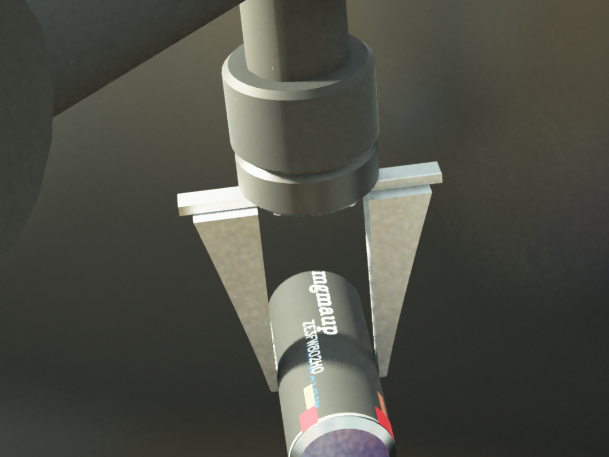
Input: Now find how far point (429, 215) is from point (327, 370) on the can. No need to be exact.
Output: Around 24 centimeters.
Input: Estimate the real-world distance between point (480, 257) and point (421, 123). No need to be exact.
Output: Around 10 centimeters.
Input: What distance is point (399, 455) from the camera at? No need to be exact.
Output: Around 102 centimeters.
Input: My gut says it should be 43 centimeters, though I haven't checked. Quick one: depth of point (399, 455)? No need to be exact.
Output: Around 102 centimeters.
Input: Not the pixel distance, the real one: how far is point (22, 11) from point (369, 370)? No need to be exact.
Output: Around 45 centimeters.
